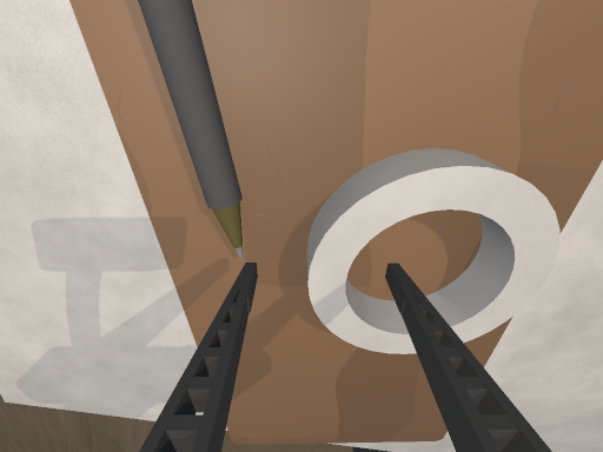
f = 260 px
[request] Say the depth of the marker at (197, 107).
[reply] 0.092 meters.
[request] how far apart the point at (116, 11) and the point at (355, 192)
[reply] 0.106 meters.
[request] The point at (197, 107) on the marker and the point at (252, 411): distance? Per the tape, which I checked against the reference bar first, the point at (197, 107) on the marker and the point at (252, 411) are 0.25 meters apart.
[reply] 0.25 meters.
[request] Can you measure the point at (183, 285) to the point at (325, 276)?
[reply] 0.089 meters.
